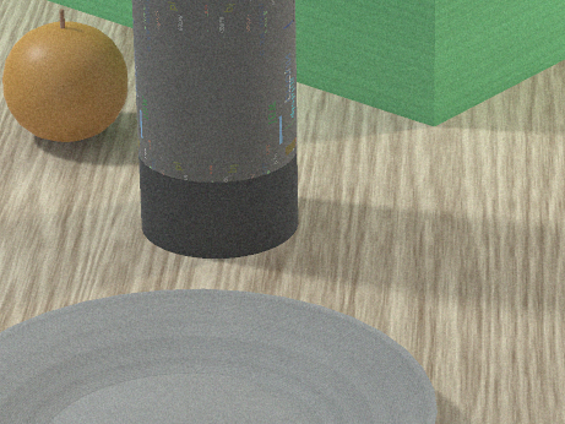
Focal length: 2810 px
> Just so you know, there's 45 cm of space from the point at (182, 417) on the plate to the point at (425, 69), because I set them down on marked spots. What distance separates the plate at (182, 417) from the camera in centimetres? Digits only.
161.6
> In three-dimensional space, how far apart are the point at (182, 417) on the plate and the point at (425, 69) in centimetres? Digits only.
45
